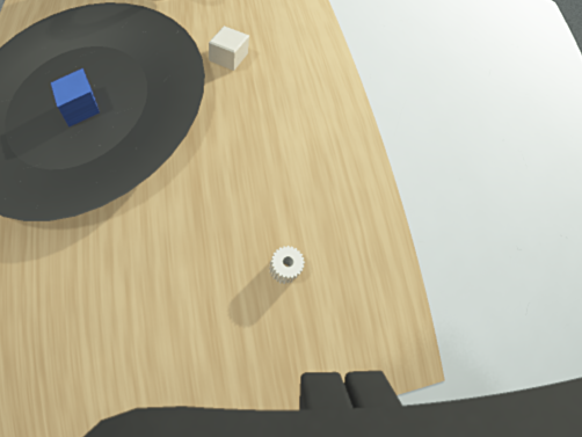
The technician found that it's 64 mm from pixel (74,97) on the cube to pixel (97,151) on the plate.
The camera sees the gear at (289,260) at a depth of 361 mm.
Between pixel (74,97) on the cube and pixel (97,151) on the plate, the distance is 64 mm.
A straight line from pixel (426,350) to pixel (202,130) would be 330 mm long.
